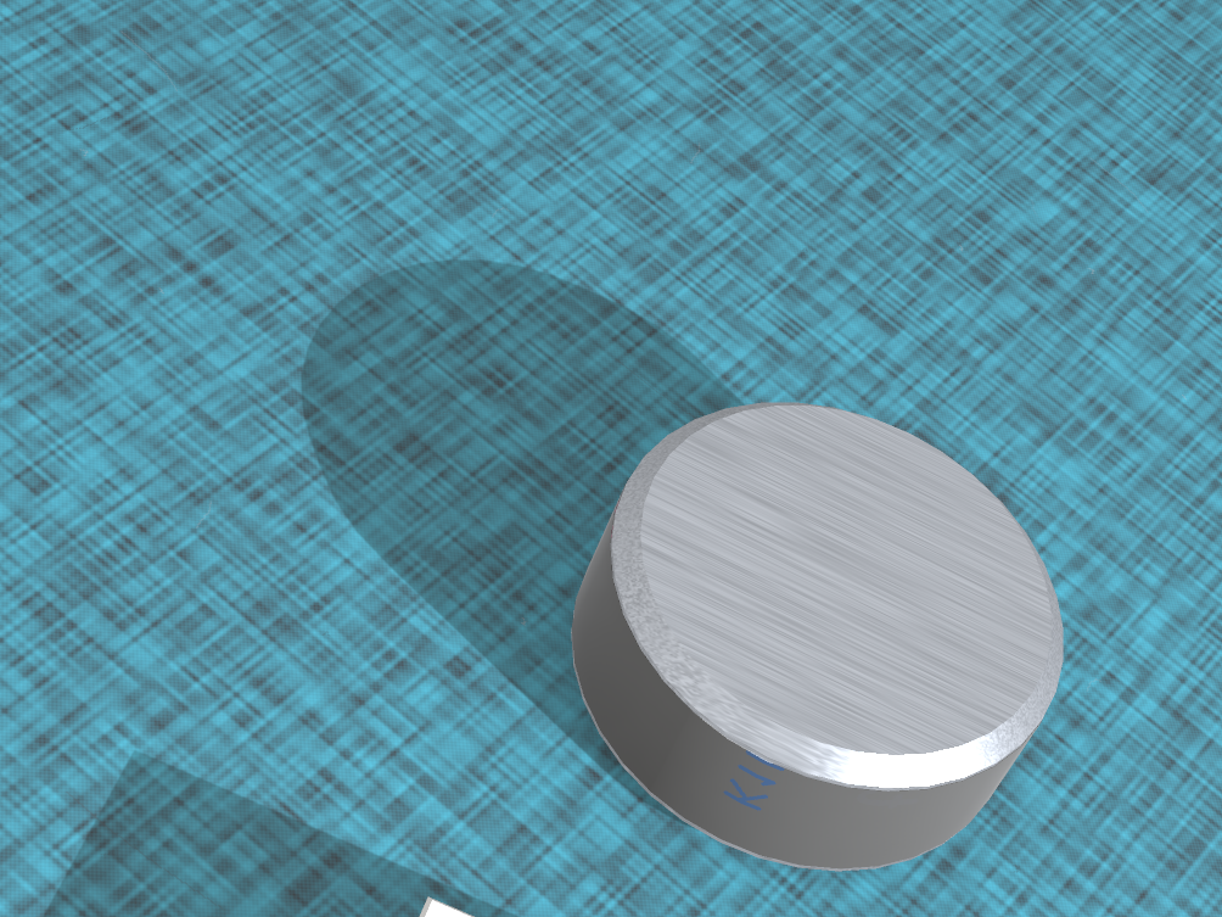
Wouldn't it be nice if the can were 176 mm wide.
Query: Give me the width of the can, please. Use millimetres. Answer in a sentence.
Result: The can measures 82 mm across.
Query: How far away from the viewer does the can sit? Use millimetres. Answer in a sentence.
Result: Measured from the camera, the can is 531 mm away.
